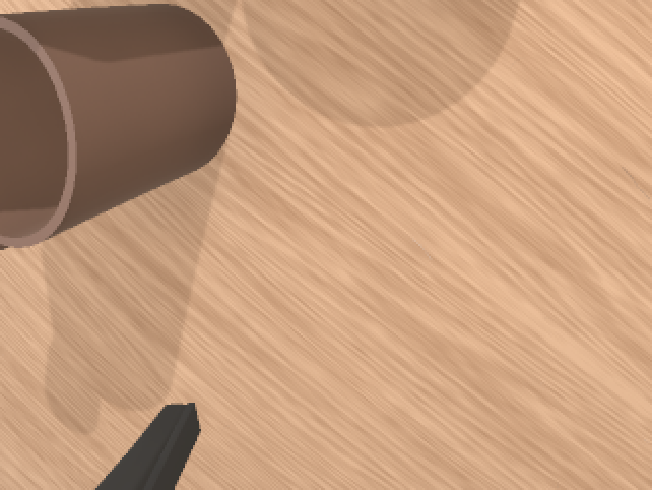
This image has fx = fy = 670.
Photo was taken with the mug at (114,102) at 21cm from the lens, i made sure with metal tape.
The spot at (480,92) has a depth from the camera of 24cm.
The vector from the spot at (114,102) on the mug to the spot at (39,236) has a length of 5cm.
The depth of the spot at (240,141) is 29cm.
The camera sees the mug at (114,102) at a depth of 21cm.
